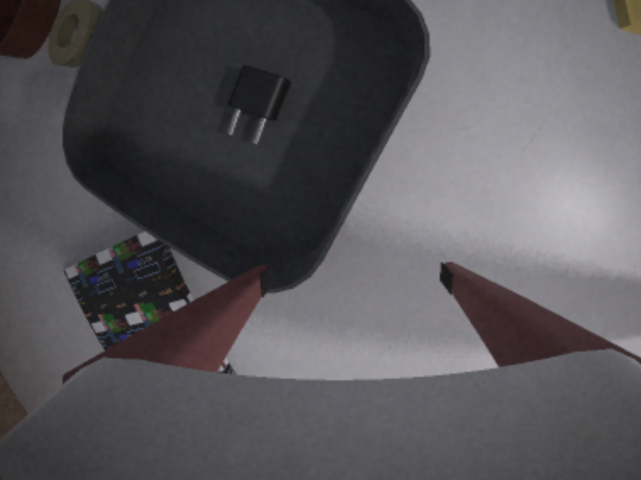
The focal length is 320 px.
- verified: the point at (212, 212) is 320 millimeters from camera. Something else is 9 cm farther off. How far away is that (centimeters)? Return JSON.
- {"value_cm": 41}
